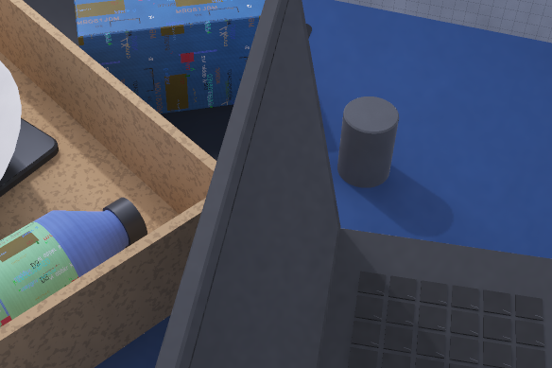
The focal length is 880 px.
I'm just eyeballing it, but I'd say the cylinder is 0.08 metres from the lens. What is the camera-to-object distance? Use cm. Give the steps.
Actual size ≈ 3.5 cm
Opposite edges: (341, 138), (393, 145)
Size in the image = √((393 − 341)² + (145 − 138)²) = 52 px
Depth = focal length × actual size ÷ size in the image = 880 × 3.5 ÷ 52 = 59.2 cm
